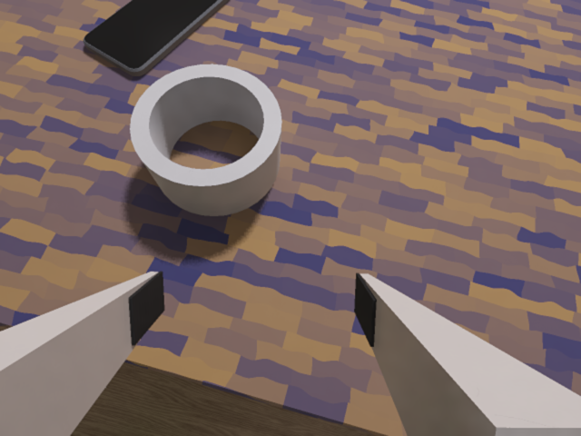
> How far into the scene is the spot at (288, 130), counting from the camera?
11 inches
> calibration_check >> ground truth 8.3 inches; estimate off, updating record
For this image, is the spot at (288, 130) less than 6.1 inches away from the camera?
No
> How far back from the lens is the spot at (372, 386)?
6.2 inches
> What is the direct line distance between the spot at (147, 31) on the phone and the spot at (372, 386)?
10.3 inches
